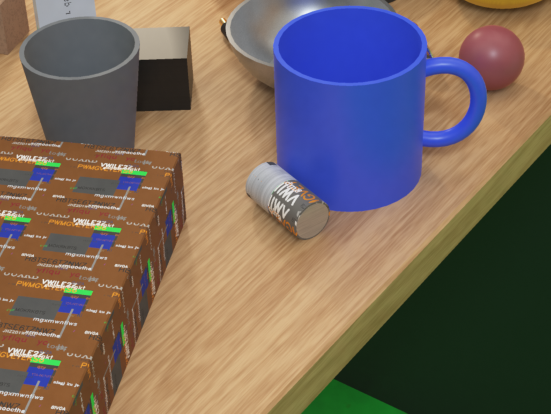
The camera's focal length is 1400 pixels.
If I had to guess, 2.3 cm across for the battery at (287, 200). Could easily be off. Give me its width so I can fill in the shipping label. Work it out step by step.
Depth ≈ 82.3 cm
Endpoints: (273, 217), (301, 183)
Span in the image = √((301 − 273)² + (217 − 183)²) = 44 px
Physical span = depth × span in the image / focal length = 82.3 × 44 / 1400 = 2.6 cm
